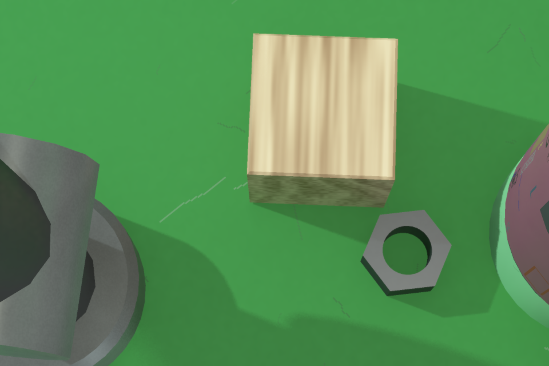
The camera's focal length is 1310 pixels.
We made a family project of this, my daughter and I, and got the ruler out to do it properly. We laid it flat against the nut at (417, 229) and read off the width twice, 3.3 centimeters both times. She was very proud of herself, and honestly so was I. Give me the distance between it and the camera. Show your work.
Physical size = 3.3 cm (given)
Edges: (370, 238), (441, 268)
Size in pixels = √((441 - 370)² + (268 - 238)²) = 77 px
Distance = focal length × physical size / size in pixels = 1310 × 3.3 / 77 = 56.1 cm
